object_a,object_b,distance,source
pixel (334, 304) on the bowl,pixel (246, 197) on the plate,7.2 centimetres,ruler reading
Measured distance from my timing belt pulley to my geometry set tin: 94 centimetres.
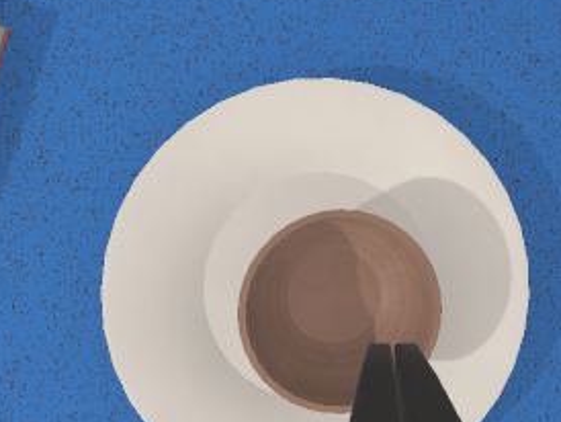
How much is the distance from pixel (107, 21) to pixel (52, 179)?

Approximately 8.5 centimetres

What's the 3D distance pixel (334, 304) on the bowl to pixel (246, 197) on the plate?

7.2 centimetres

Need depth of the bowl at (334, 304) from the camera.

Approximately 30.5 centimetres

